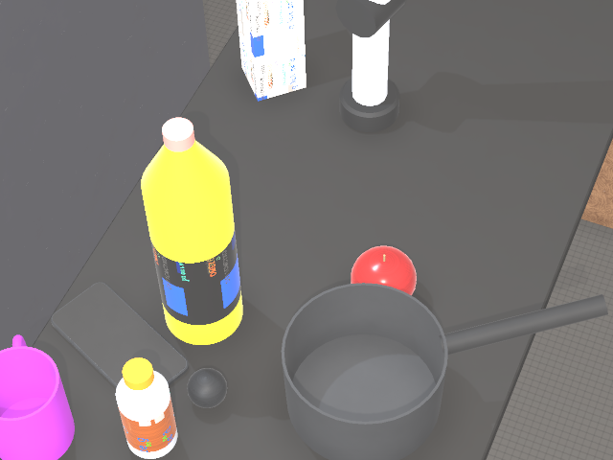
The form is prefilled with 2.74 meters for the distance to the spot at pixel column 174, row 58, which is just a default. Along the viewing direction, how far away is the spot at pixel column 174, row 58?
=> Looks like 2.51 meters.
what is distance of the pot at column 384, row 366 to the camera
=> About 1.53 meters from the camera.
